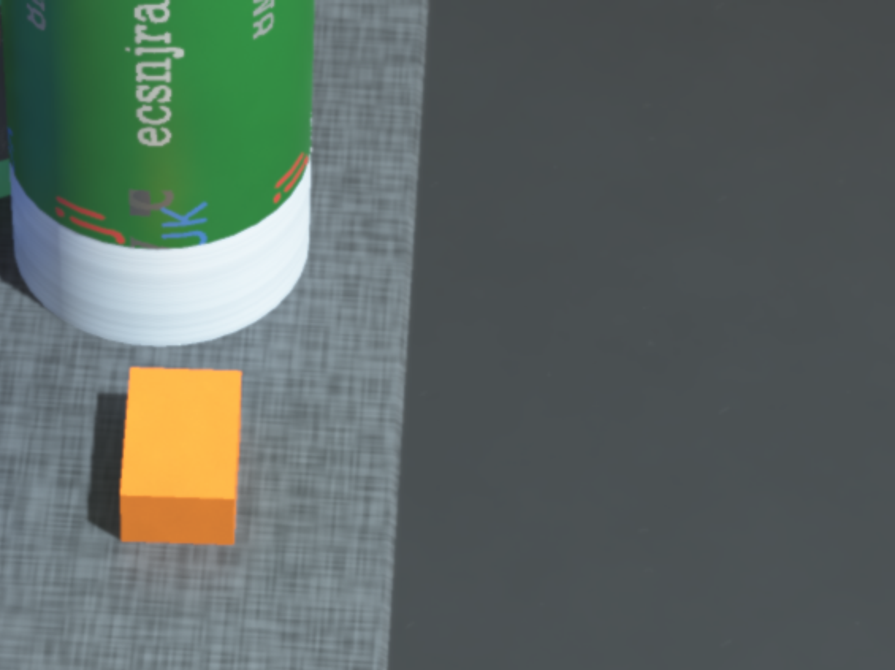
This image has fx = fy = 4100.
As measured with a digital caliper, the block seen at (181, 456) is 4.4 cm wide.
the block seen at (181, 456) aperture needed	4.4 cm
